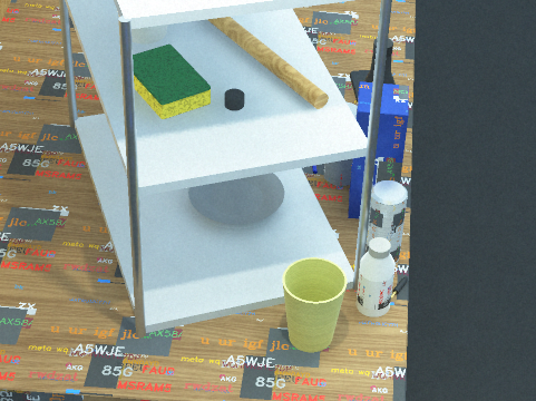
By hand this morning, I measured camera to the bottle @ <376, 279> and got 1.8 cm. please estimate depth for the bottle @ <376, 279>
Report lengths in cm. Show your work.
1.8 cm can't be right, so I'll go by the picture.
Physical size ~ 4.8 cm
Endpoints: (358, 275), (393, 279)
Size in the image = sqrt((393 - 358)**2 + (279 - 275)**2) = 35 px
Focal length ~ 1280 px
Depth = focal length * physical size / size in the image = 1280 * 4.8 / 35 = 175.5 cm
